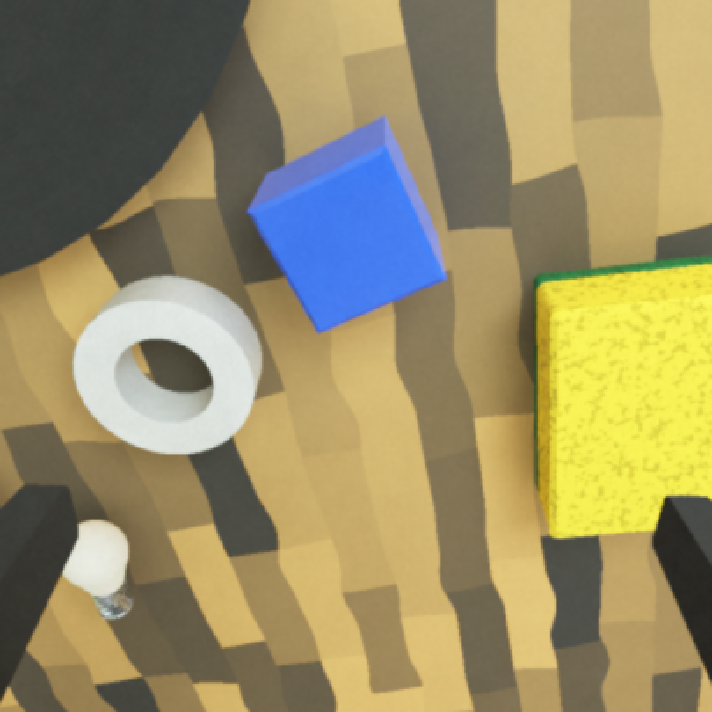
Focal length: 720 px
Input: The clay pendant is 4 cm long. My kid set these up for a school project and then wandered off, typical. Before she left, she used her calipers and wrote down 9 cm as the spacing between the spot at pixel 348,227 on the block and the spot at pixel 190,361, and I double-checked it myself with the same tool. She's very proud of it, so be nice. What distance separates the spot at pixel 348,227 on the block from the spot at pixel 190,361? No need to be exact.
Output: Straight line: 9 cm.
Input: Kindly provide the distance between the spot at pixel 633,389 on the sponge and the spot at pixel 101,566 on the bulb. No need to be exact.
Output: 19 cm
